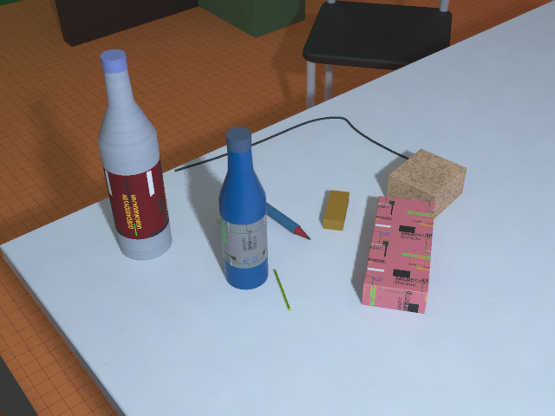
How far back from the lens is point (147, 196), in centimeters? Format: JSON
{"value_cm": 95}
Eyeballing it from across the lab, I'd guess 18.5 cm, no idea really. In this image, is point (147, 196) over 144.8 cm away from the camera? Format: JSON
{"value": false}
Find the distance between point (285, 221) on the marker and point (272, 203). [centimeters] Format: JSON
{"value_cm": 6.6}
